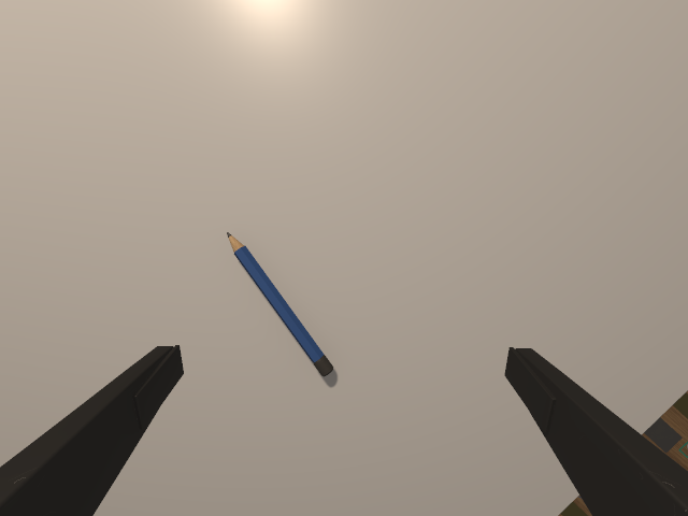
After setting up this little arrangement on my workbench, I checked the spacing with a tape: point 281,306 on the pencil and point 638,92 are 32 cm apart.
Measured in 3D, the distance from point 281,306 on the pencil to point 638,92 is 32 cm.
